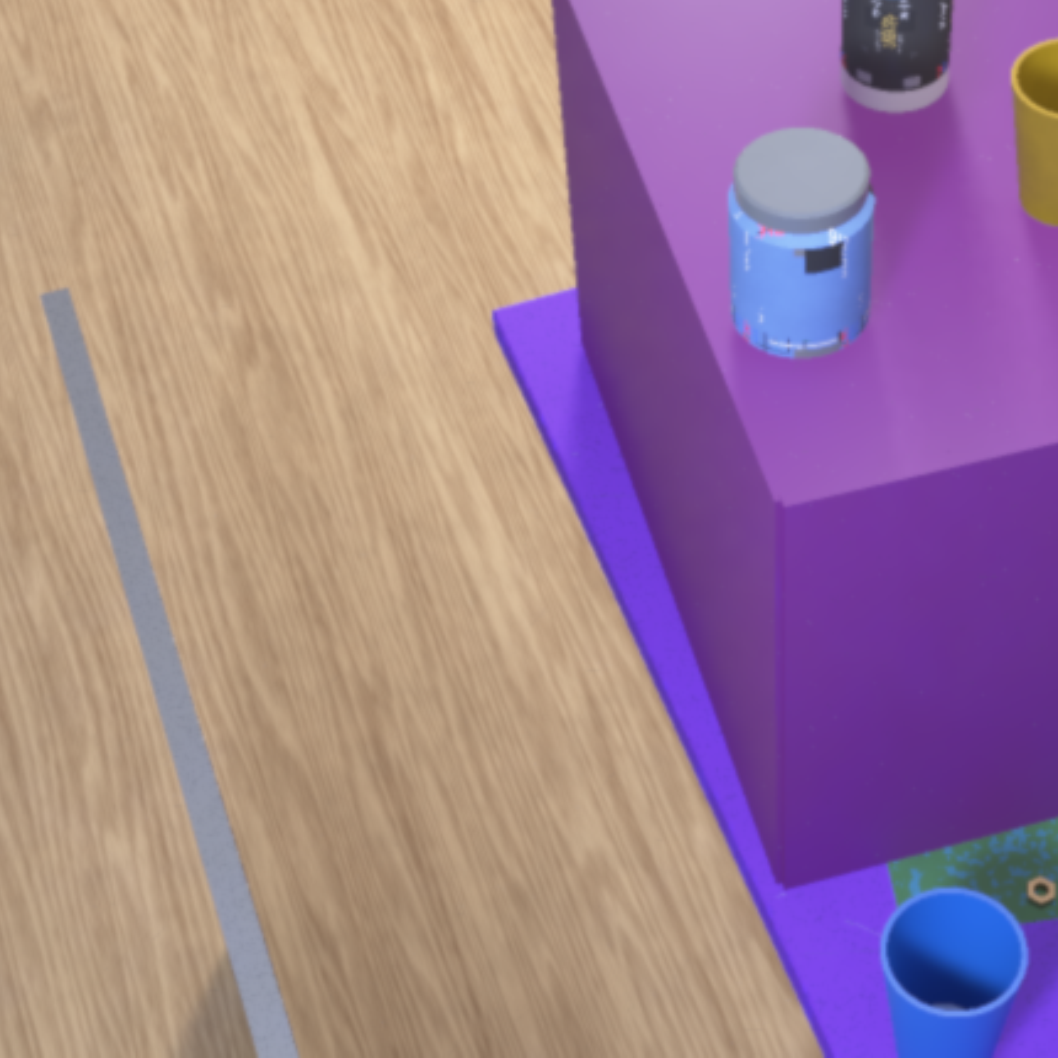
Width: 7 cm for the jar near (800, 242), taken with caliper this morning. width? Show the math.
Actual span = 7.0 cm (from the question)
There's nothing to calculate: the width is 7.0 cm.
